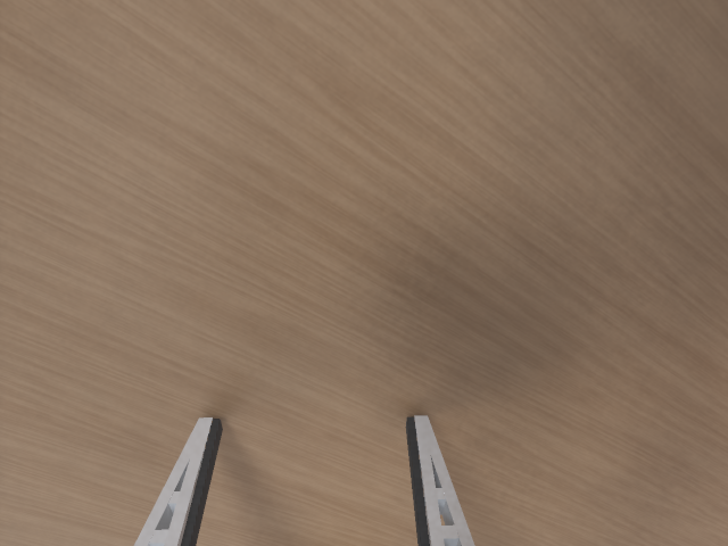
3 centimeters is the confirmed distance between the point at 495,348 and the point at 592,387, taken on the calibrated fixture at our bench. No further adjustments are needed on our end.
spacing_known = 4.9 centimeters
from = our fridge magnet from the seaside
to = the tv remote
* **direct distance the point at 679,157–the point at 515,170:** 3 centimeters
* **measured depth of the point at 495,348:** 11 centimeters
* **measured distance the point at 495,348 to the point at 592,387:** 3 centimeters
